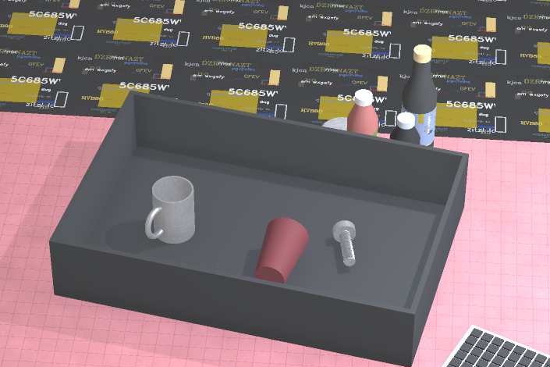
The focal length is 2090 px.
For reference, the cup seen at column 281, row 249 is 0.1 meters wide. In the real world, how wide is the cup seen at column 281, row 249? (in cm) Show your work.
Actual span = 10.0 cm (as stated)
No estimate is needed, so the answer is 10.0 cm.
